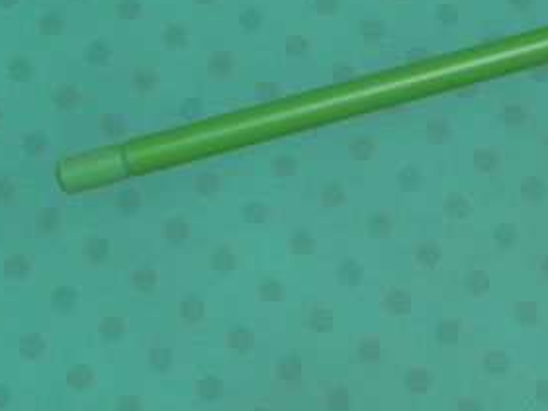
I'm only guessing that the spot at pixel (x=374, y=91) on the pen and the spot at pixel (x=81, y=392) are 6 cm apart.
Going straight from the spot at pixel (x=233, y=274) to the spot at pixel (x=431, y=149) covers 4 cm.
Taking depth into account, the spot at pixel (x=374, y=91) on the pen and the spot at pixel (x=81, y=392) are 8 cm apart.
